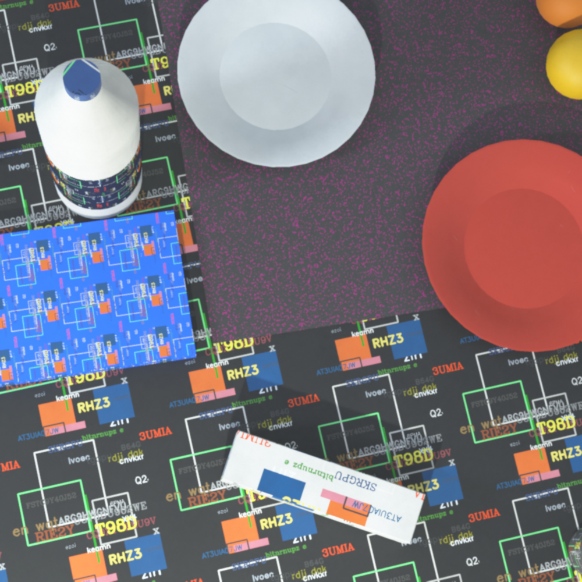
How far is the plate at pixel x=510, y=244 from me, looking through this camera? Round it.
57in
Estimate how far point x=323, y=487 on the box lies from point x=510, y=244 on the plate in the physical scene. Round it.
13in
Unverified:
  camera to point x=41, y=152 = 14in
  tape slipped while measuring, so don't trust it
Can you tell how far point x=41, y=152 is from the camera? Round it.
56in
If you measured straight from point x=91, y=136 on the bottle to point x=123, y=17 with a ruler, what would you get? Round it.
13in
